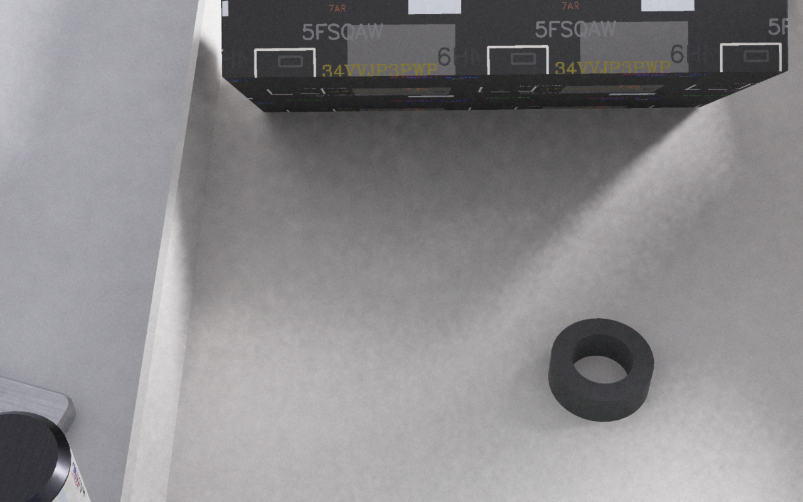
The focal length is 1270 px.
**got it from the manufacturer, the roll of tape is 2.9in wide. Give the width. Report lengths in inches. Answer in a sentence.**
The width of the roll of tape is 2.9in.

